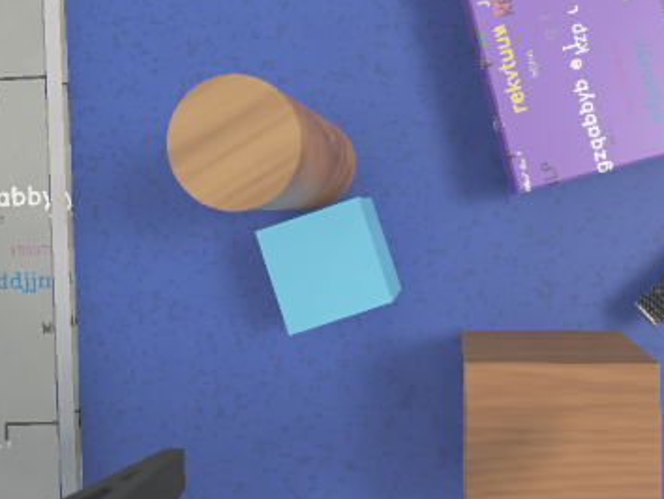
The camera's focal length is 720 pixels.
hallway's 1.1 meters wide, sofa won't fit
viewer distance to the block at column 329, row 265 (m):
0.186
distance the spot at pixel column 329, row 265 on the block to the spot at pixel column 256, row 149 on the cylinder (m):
0.052
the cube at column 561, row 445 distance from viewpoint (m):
0.163
